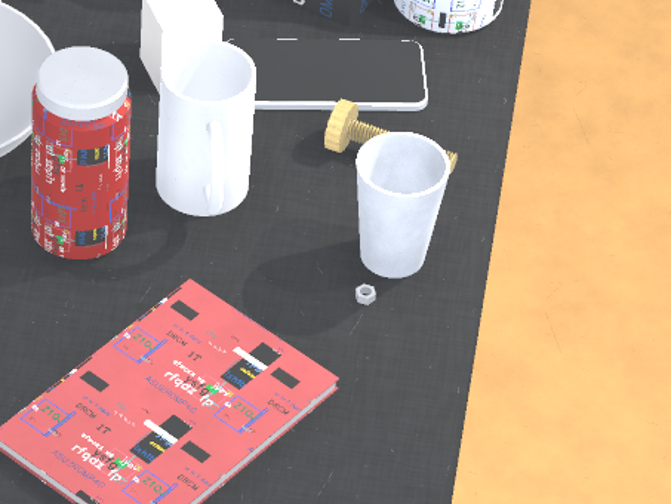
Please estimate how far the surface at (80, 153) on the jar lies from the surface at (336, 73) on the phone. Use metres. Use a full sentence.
A straight line from the surface at (80, 153) on the jar to the surface at (336, 73) on the phone would be 0.29 meters long.
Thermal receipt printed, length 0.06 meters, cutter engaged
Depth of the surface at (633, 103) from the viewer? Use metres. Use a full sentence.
The distance between the lens and the surface at (633, 103) is 3.66 meters.
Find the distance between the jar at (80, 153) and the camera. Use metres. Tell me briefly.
The camera depth at the jar at (80, 153) is 2.3 meters.
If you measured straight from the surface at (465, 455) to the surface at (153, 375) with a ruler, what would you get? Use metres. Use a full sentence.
The 3D distance between the surface at (465, 455) and the surface at (153, 375) comes to 1.04 meters.
